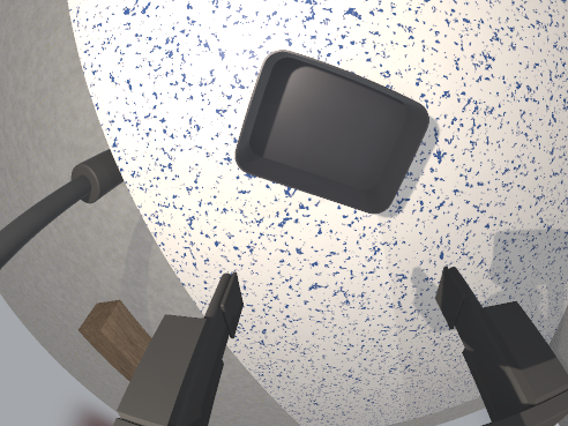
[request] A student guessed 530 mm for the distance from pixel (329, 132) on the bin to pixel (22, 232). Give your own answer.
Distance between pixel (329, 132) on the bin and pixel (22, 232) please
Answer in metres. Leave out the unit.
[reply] 0.521
